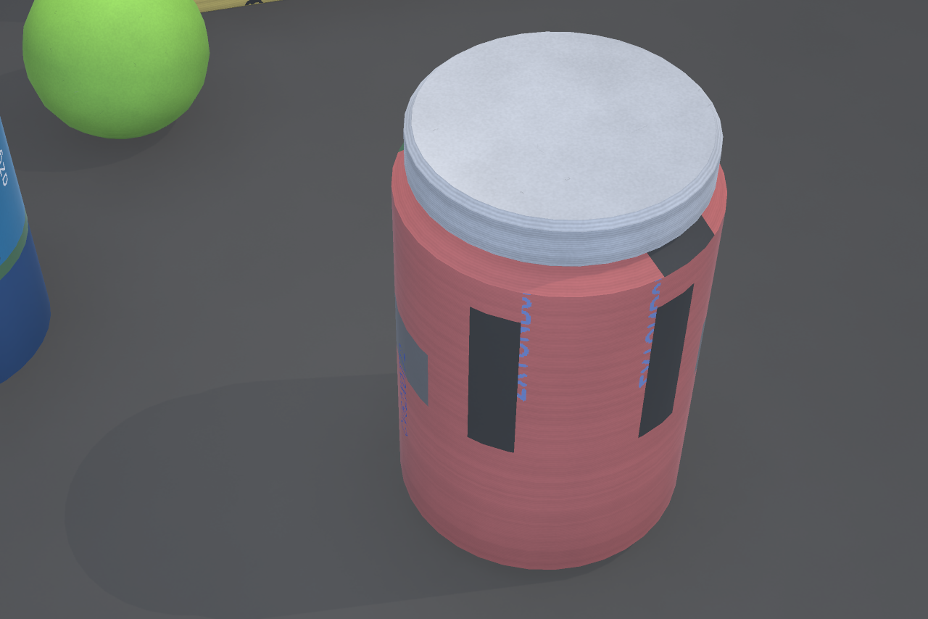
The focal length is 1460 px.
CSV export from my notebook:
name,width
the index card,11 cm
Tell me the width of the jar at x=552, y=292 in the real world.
roughly 8.4 cm
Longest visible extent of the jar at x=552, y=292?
15.6 cm.
